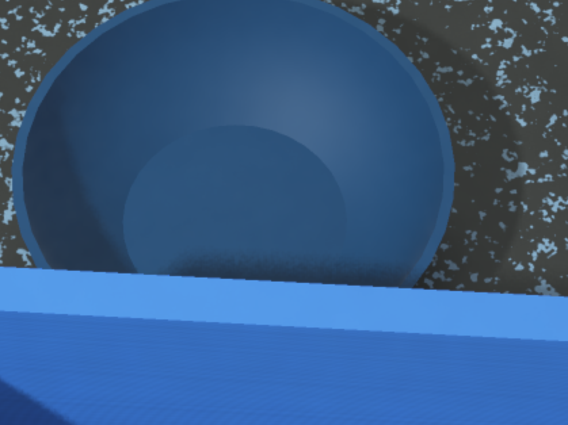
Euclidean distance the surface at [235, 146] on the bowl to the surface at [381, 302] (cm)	16.3
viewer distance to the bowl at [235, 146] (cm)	58.6
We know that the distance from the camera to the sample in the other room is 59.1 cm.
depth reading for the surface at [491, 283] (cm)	56.9
